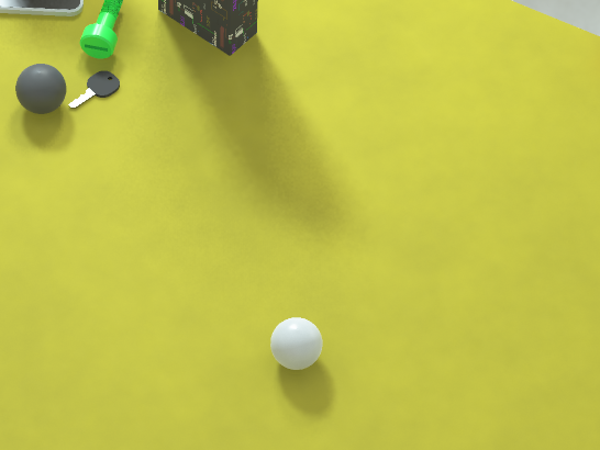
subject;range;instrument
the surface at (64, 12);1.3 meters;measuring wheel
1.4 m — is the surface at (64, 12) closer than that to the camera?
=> yes
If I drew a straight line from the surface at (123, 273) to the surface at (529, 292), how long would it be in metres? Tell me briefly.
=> 0.26 m
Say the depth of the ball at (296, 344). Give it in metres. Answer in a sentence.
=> That's 1.11 m.
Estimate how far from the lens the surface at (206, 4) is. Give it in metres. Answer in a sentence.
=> The camera is 1.27 m from the surface at (206, 4).
